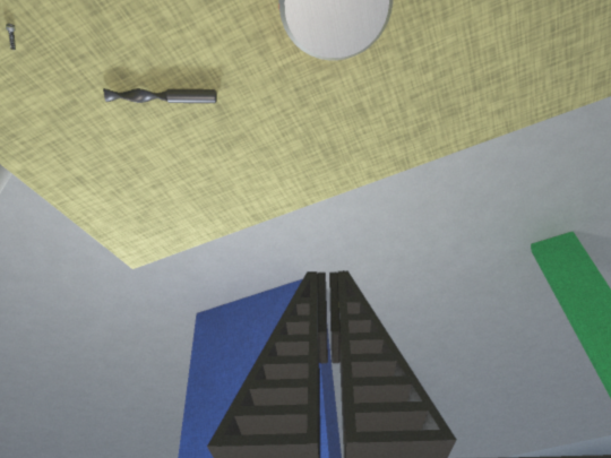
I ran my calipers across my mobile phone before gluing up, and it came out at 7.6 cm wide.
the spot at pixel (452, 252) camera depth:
168.6 cm
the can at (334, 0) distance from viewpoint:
31.6 cm
